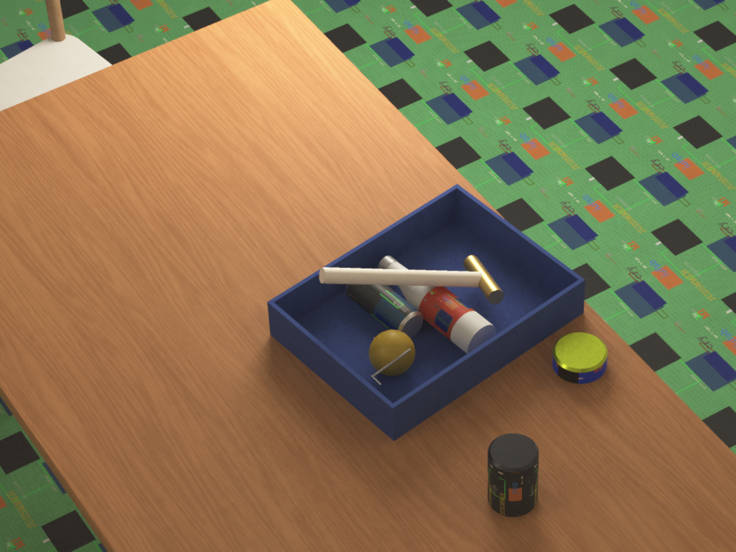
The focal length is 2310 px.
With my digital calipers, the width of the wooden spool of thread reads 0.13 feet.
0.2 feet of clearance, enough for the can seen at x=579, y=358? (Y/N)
N
